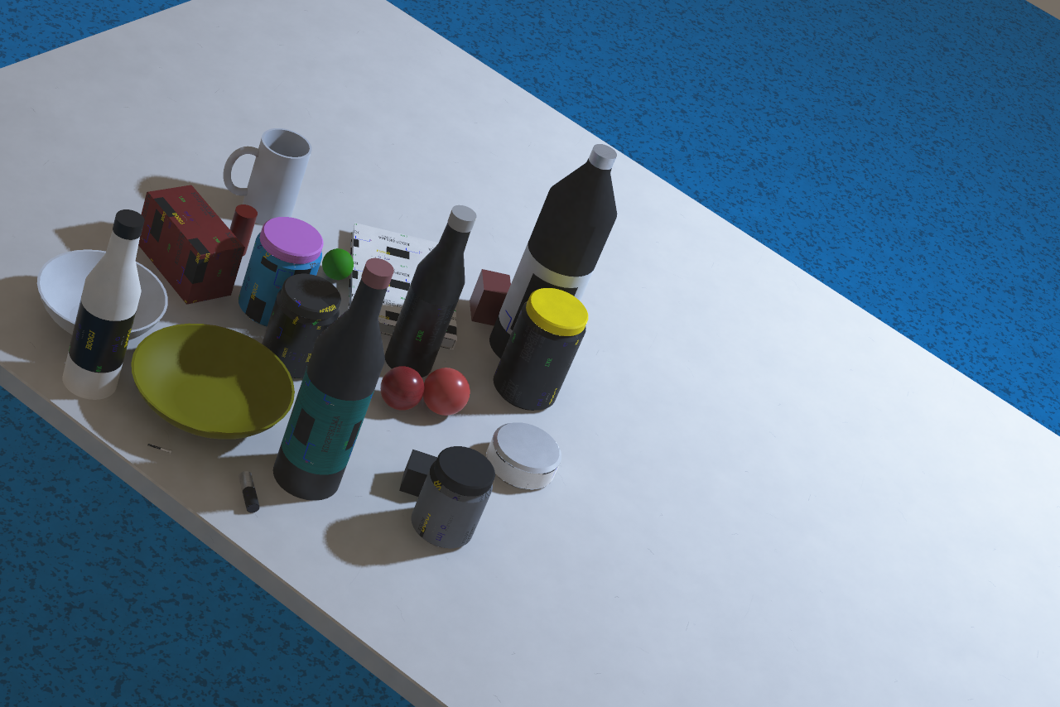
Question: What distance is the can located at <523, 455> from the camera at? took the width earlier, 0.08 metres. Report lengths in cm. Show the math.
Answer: Real size ~ 8.0 cm (given)
Edges: (491, 441), (556, 470)
Size in pixels = sqrt((556 - 491)**2 + (470 - 441)**2) = 71 px
Focal length ~ 1910 px
Distance from the camera = focal length * real size / size in pixels = 1910 * 8.0 / 71 = 215.2 cm
